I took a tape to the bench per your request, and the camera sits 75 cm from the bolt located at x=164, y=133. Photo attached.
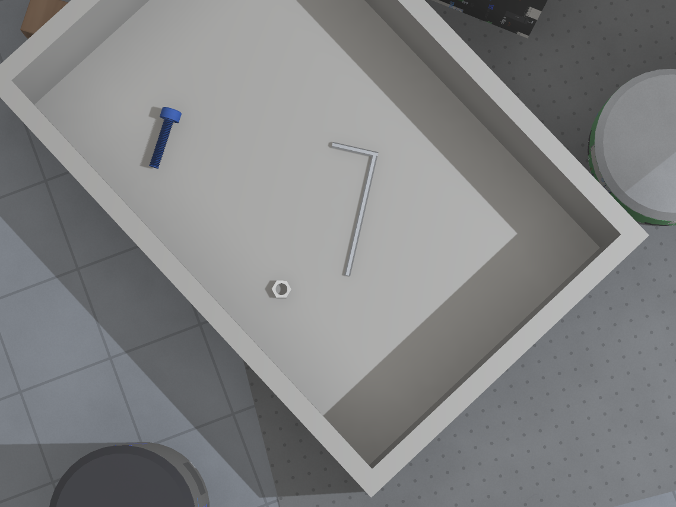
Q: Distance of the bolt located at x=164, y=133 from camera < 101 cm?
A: yes
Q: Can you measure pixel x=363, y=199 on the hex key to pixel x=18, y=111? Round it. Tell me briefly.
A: 15 cm
